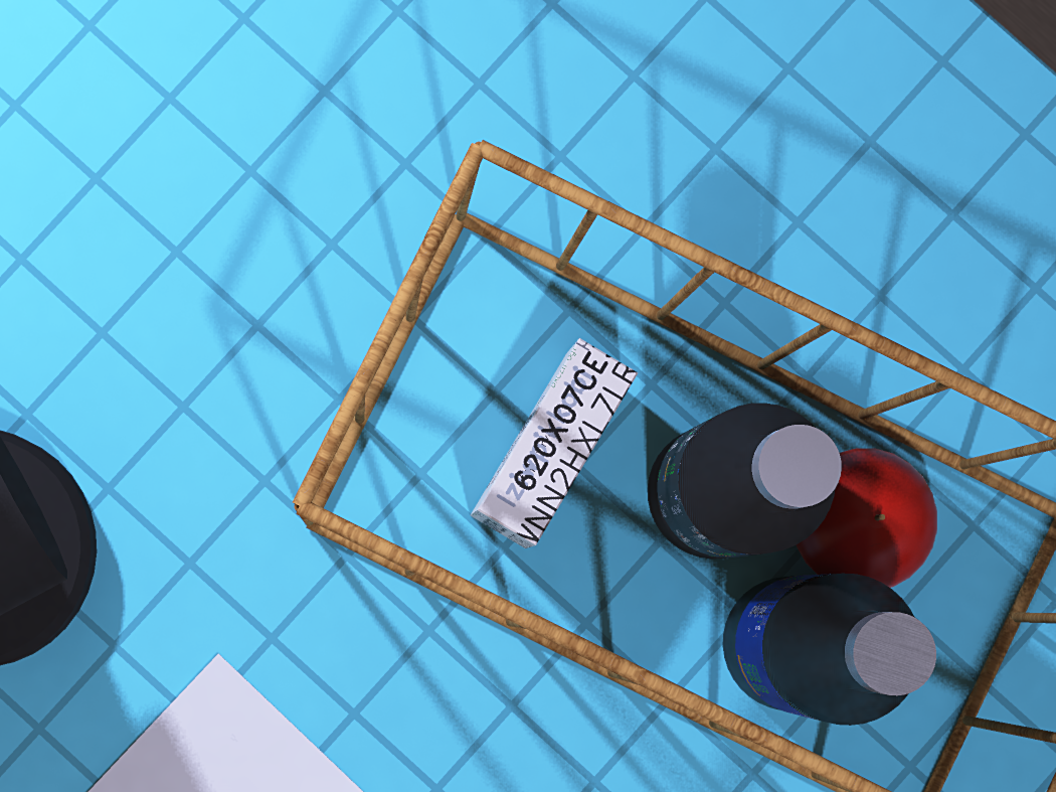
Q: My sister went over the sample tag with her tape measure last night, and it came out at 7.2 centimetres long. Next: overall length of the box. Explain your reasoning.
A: Distance ≈ 110.7 cm
Edges: (500, 533), (607, 354)
Size in the image = sqrt((607 - 500)^2 + (533 - 354)^2) = 209 px
Focal length ≈ 2610 px
True size = distance * size in the image / focal length = 110.7 * 209 / 2610 = 8.9 cm
